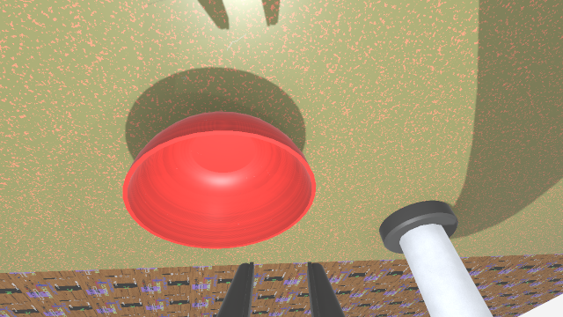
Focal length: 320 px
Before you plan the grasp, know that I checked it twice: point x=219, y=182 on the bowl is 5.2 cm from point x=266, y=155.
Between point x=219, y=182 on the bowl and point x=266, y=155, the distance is 5.2 cm.
